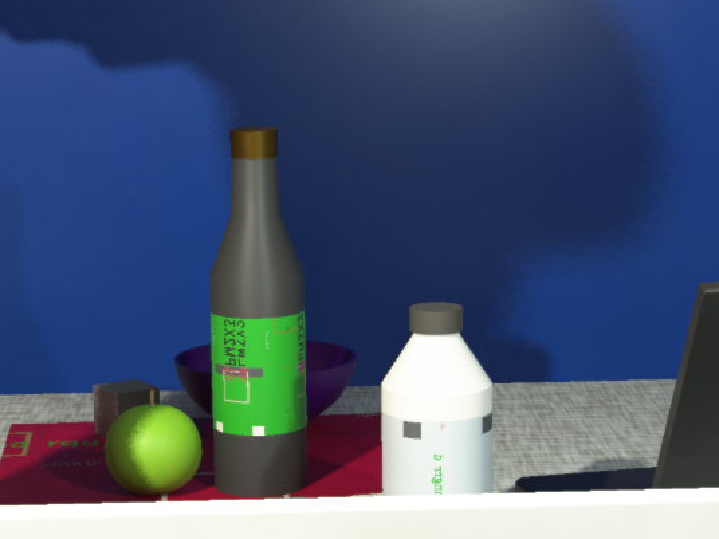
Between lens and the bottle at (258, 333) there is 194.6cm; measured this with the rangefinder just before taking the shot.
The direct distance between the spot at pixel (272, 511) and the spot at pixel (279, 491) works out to 70.5cm.
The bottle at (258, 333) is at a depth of 194.6cm.
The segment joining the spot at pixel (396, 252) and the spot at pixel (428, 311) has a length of 86.9cm.
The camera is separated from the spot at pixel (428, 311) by 175.1cm.
